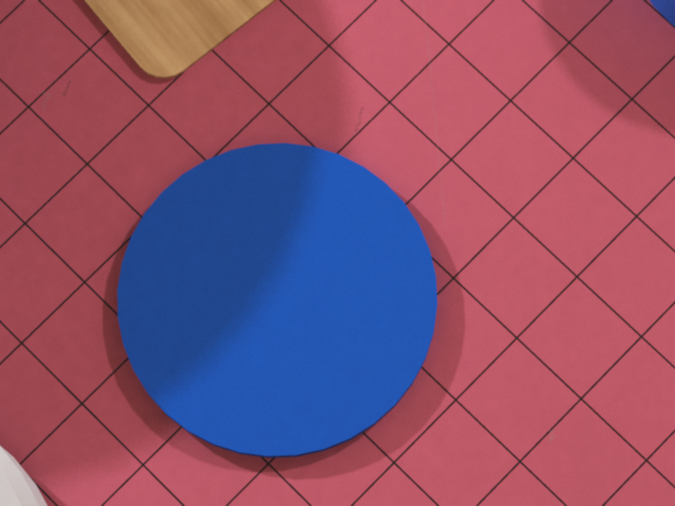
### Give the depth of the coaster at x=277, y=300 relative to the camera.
I'd estimate 652 mm.

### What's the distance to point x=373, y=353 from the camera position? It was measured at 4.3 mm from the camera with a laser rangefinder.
It looks closer to 647 mm, so I'd double-check that 4.3 mm.

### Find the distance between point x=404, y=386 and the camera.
Looks like 644 mm.

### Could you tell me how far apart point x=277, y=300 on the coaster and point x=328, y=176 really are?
Around 41 mm, point to point.

